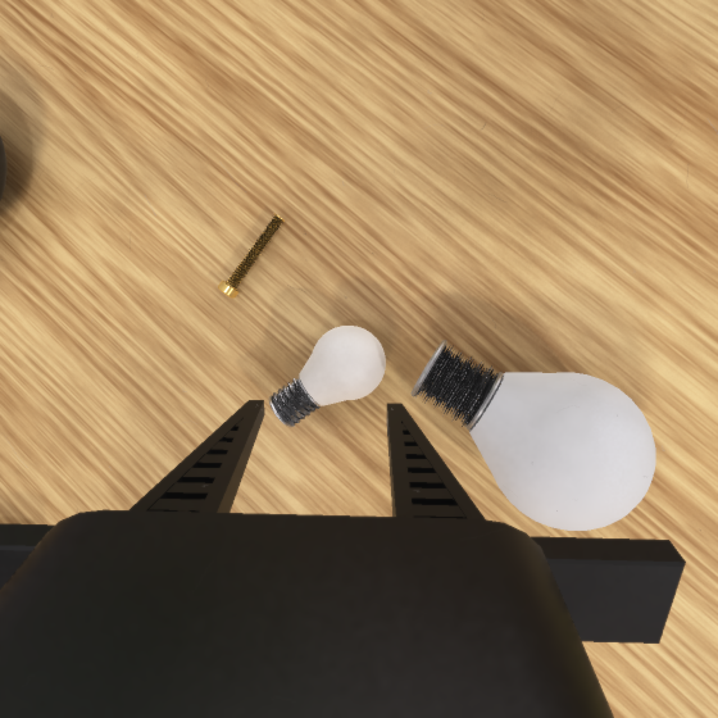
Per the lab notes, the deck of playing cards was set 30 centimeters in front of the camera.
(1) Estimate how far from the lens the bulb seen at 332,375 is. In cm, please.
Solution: It's 20.7 cm away.
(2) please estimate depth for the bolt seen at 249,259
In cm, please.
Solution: 23.8 cm from the camera.
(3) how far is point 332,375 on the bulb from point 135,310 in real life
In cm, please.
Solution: ~11.3 cm
